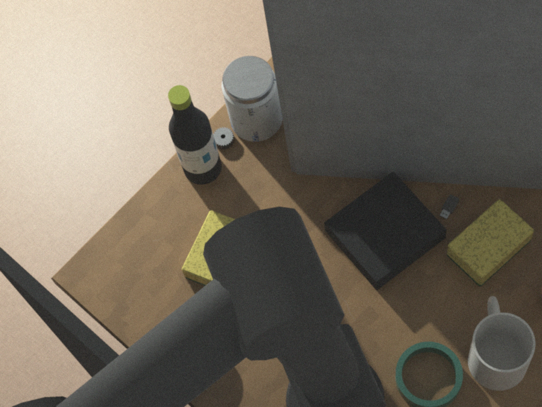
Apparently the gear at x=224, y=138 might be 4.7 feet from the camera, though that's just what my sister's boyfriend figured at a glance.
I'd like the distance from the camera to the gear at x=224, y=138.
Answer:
Estimated at 5.9 feet.
